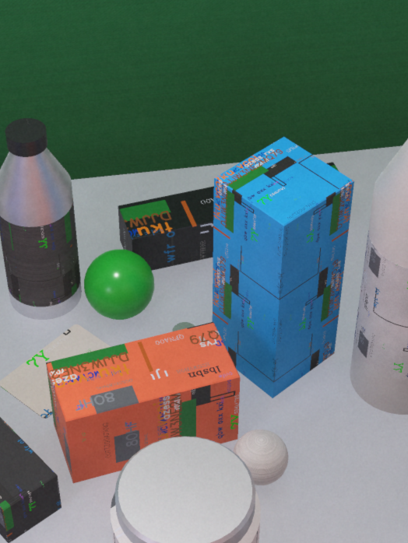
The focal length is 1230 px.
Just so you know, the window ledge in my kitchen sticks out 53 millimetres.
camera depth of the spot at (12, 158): 911 millimetres.
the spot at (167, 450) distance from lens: 728 millimetres.
